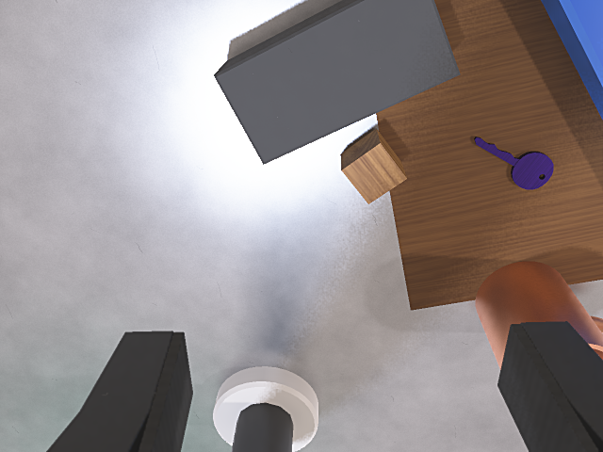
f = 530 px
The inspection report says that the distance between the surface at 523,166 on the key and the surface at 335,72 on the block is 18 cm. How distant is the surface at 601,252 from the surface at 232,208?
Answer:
Straight line: 32.4 cm.
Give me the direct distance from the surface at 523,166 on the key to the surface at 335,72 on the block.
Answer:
No need to estimate: it's 18 cm.
